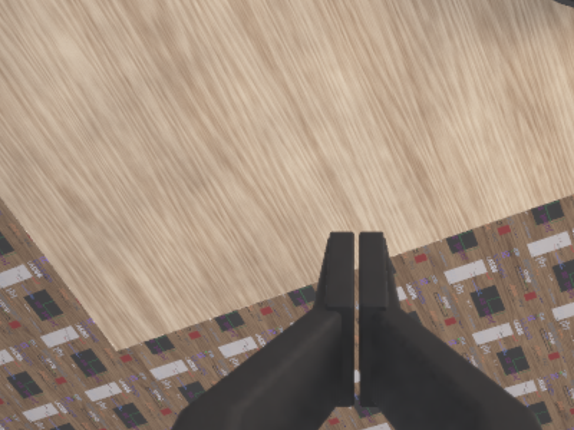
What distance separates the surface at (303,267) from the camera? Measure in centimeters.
The distance between the lens and the surface at (303,267) is 51 centimetres.
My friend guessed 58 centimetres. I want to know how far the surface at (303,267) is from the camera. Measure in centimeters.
Relative to the camera, the surface at (303,267) sits at a depth of 51 centimetres.
